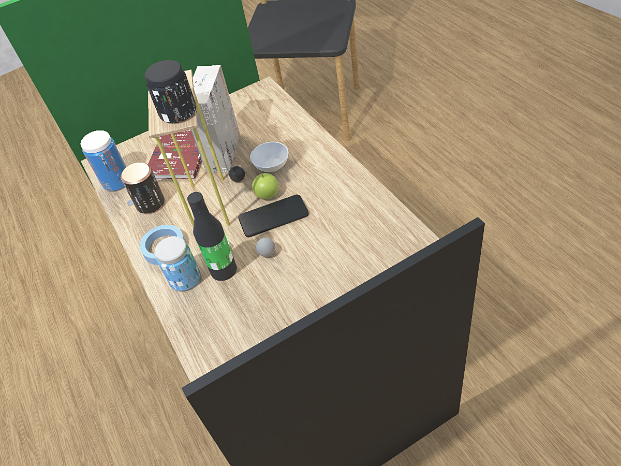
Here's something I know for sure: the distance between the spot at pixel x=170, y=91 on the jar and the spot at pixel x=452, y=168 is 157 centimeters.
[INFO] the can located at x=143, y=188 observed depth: 139 centimeters
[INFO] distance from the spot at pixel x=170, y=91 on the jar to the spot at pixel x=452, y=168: 157 centimeters
